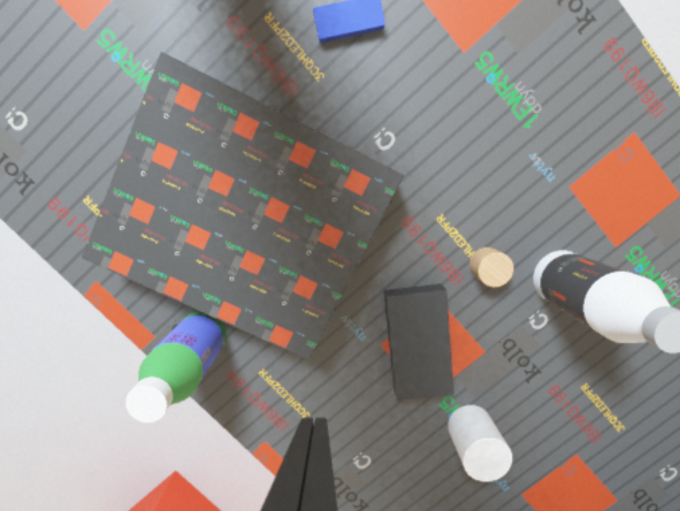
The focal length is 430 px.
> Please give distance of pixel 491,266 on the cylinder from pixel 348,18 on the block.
26.6 centimeters.
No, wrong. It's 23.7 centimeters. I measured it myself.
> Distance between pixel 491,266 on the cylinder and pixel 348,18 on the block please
23.7 centimeters.
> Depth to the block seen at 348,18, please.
34.1 centimeters.
